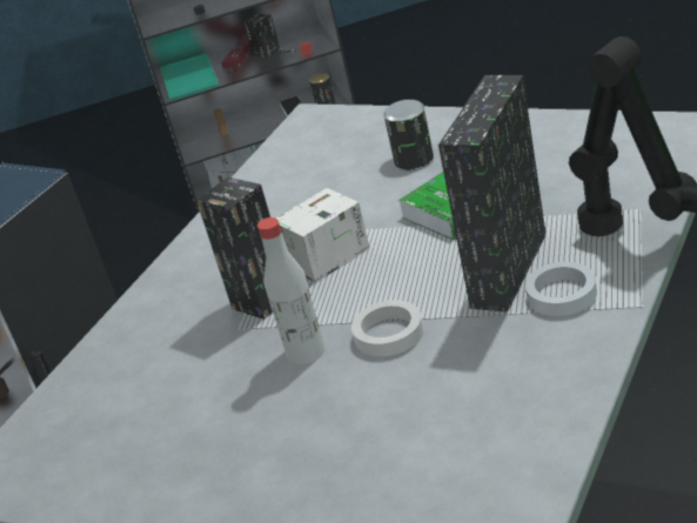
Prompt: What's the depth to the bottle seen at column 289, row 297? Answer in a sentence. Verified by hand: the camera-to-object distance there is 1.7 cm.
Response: It looks closer to 1.71 metres, so I'd double-check that 1.7 cm.

